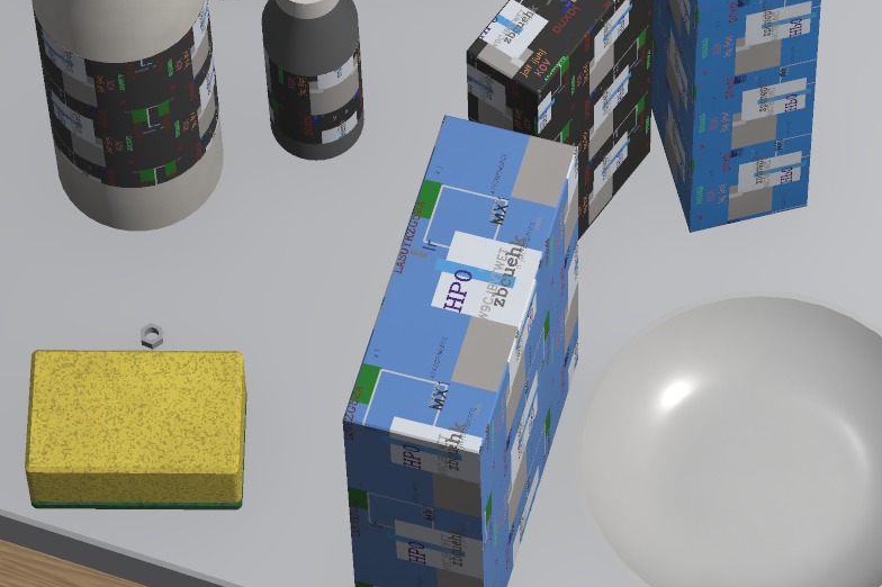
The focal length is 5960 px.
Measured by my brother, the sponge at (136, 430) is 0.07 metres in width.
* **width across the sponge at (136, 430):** 0.07 metres
